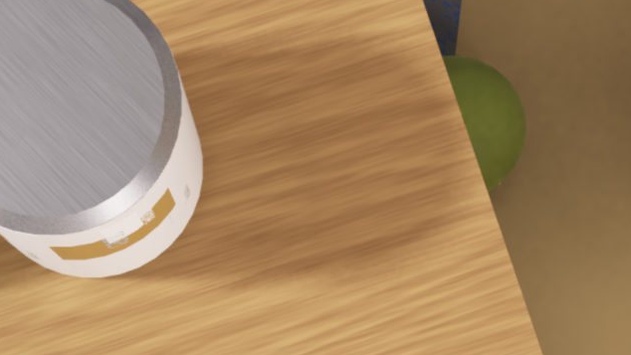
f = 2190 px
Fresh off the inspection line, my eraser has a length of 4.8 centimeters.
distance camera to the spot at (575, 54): 116.2 centimeters
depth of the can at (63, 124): 54 centimeters
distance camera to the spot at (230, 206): 66.1 centimeters
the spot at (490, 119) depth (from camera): 108.8 centimeters
